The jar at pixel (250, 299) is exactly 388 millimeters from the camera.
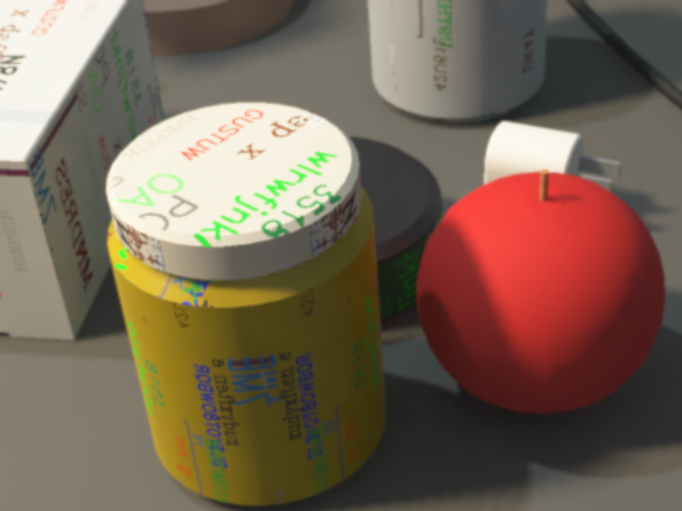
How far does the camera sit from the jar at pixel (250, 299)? 388 millimeters.
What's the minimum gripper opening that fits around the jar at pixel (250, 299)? 85 millimeters.
